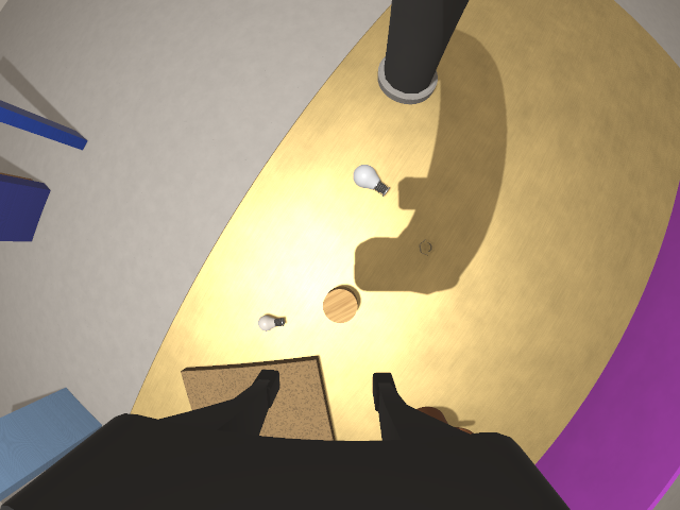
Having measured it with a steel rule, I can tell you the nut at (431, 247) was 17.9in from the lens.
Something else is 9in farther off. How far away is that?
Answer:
26.9in
